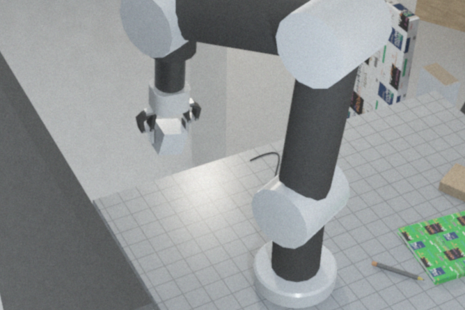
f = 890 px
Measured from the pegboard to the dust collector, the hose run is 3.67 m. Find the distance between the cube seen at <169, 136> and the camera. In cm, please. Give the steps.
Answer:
Physical size ≈ 5.4 cm
Opposite edges: (155, 136), (186, 136)
Size in the image = 186 - 155 = 31 px
Distance = focal length * physical size / size in the image = 890 * 5.4 / 31 = 155.0 cm
